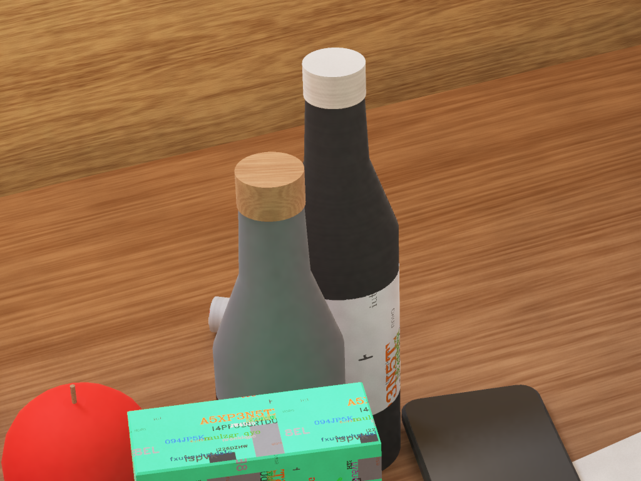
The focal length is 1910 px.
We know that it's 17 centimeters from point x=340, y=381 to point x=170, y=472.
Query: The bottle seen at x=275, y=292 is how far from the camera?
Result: about 86 centimeters
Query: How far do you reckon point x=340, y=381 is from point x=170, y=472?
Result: 17 centimeters
